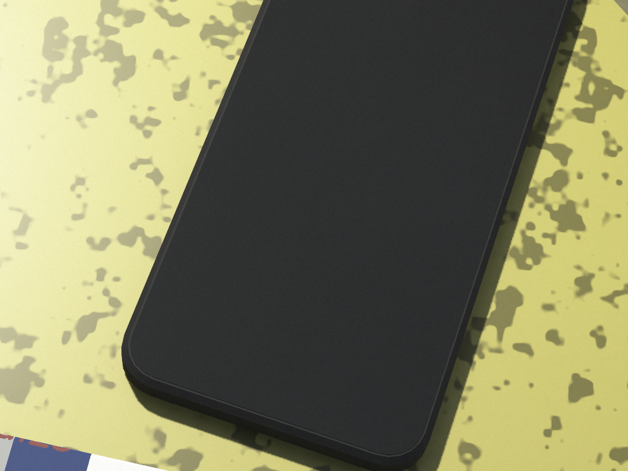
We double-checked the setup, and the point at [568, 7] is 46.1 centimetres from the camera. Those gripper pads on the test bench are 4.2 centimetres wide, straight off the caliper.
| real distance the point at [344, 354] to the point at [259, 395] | 2 centimetres. |
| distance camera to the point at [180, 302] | 41.9 centimetres. |
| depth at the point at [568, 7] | 46.1 centimetres. |
